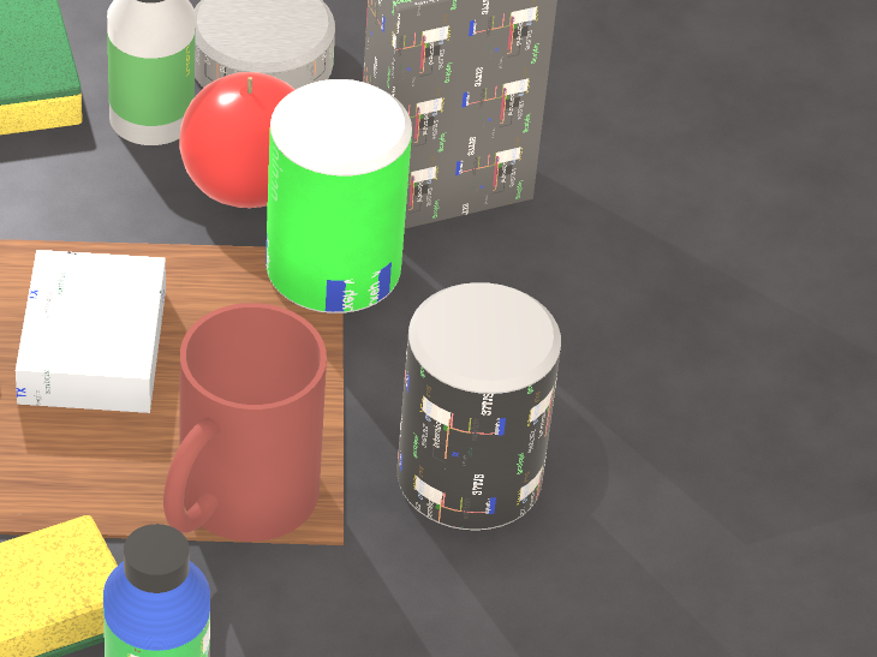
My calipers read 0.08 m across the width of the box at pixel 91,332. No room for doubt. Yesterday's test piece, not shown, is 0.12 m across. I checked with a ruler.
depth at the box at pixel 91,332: 1.69 m
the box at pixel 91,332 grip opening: 0.08 m
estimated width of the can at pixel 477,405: 0.08 m
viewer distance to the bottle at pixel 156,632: 1.47 m
